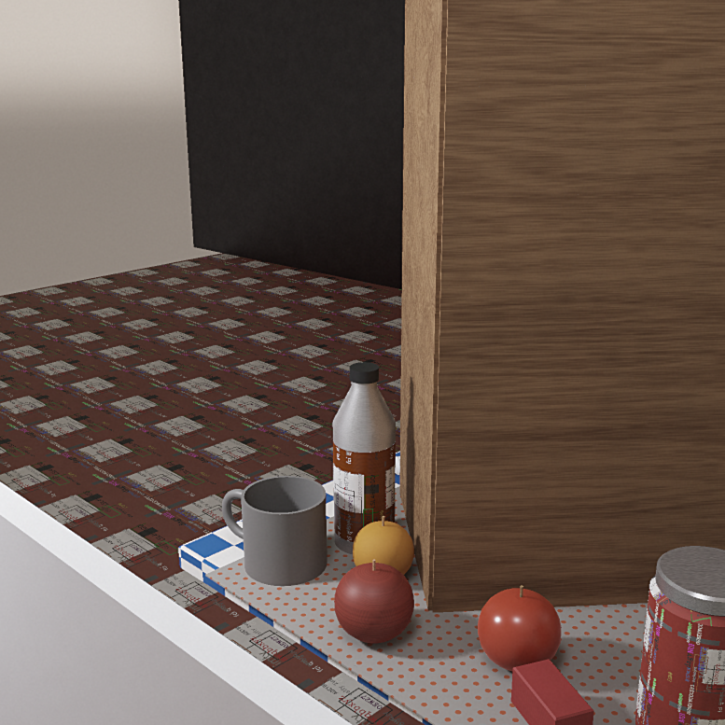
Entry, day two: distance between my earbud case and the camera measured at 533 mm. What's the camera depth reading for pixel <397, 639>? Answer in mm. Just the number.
864
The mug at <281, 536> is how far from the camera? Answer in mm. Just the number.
929
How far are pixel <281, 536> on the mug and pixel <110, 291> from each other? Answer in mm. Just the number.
4520
